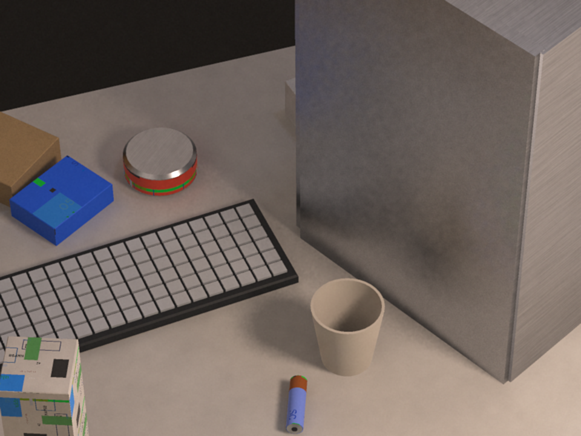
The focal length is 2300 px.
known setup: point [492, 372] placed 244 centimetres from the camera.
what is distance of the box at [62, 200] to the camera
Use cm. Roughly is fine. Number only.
259
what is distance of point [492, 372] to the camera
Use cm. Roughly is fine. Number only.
244
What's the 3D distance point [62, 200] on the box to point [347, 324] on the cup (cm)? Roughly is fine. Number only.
37
